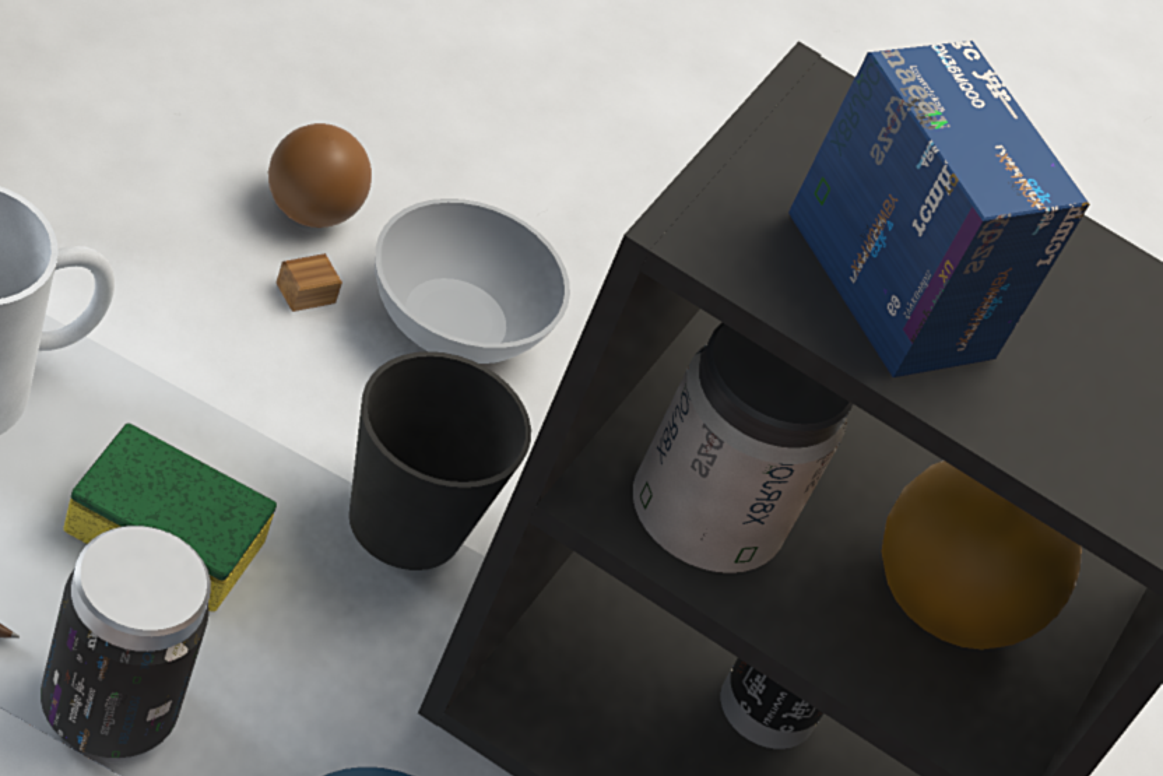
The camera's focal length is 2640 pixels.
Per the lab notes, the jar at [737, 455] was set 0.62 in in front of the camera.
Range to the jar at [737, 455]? 0.62 in can't be right. It looks like about 42.5 in.
